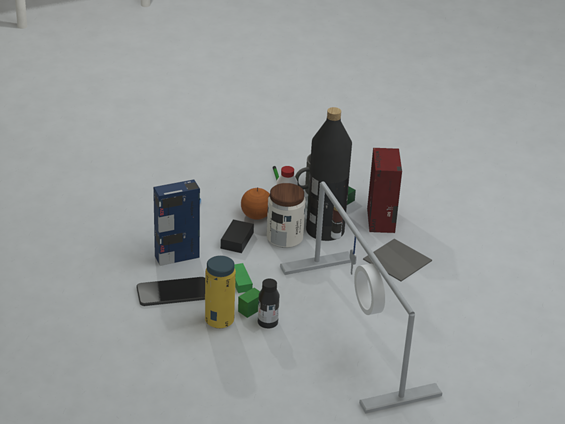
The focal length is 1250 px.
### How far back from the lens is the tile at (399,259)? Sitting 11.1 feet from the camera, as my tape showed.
The depth is 11.1 feet.

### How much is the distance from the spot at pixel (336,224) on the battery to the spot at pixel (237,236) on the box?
I get 1.2 feet.

